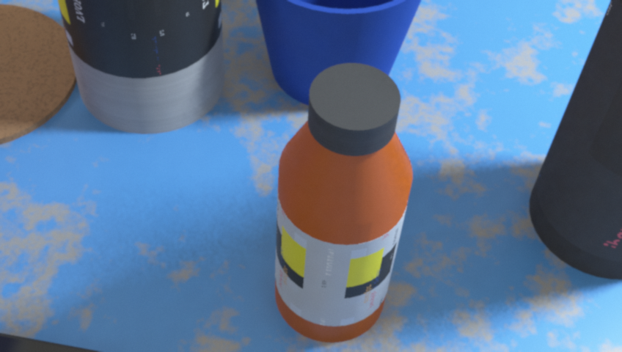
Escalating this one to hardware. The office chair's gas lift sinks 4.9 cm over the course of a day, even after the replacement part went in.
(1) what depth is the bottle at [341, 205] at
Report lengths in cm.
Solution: 29.4cm.
